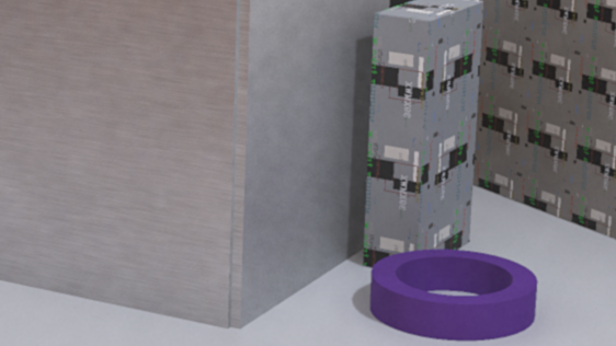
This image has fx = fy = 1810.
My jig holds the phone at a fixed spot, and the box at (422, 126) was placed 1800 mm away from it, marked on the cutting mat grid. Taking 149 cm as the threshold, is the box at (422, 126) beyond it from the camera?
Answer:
yes
